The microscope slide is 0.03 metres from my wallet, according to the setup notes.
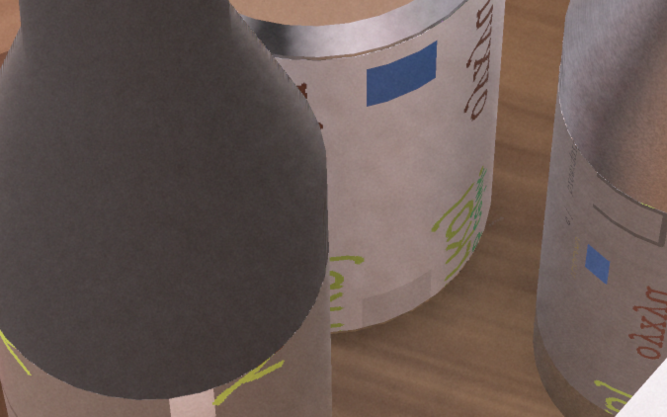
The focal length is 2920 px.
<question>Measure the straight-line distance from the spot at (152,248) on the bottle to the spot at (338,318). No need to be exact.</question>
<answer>I'd say 0.16 metres.</answer>
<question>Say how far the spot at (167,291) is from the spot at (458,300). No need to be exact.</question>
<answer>Straight line: 0.17 metres.</answer>
